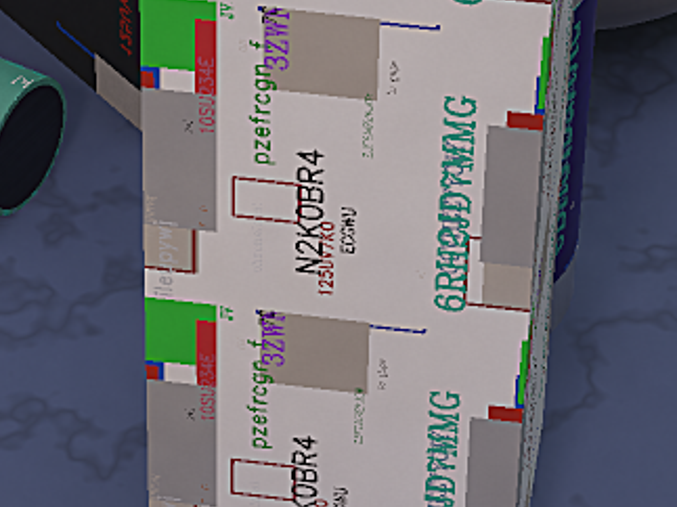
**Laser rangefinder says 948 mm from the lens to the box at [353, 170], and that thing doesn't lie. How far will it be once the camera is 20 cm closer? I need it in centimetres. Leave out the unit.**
74.8

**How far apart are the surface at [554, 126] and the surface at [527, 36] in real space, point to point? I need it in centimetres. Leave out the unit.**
8

